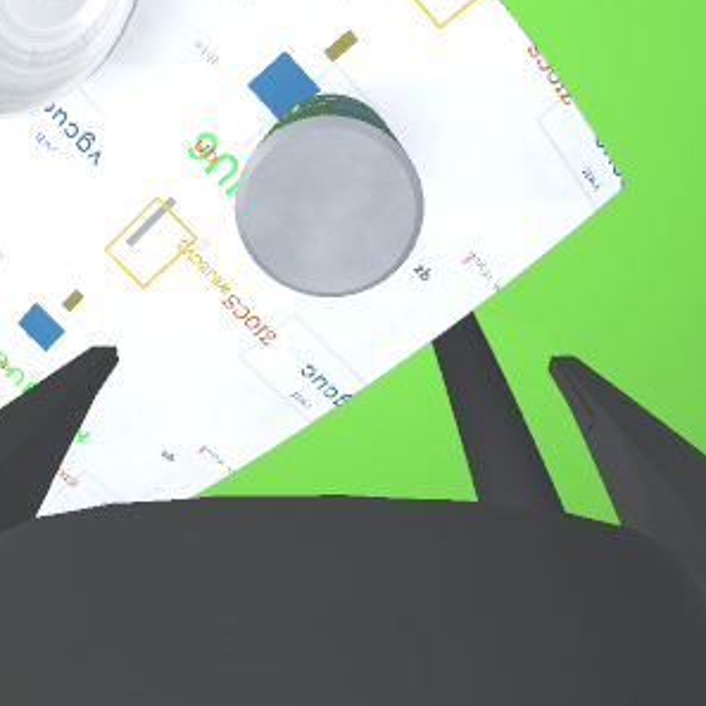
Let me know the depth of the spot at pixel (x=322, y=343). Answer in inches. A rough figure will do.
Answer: 14 in
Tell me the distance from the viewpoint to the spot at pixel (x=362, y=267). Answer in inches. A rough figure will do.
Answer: 8 in
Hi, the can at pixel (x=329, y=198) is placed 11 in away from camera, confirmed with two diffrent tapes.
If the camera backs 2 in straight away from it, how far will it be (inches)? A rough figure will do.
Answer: 13 in
